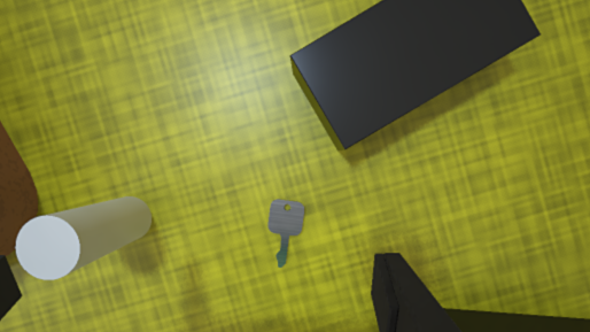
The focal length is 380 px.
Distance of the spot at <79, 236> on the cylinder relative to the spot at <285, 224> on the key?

107 mm.

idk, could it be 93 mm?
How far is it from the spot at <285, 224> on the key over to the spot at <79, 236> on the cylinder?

107 mm.

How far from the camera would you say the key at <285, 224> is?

226 mm.

